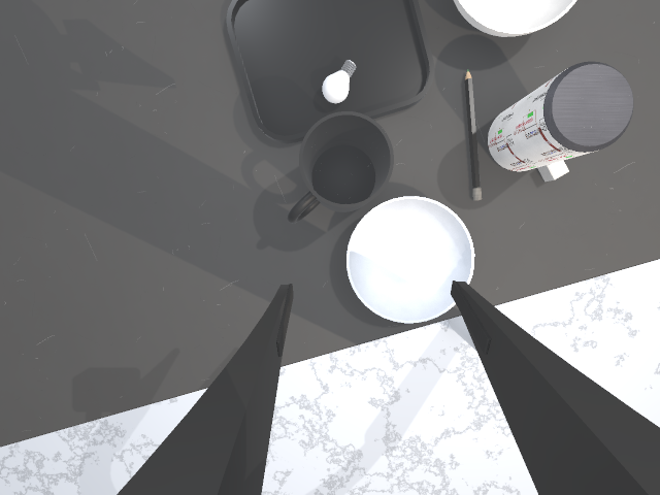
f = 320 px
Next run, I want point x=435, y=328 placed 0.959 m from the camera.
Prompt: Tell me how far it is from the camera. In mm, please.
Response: About 1124 mm.

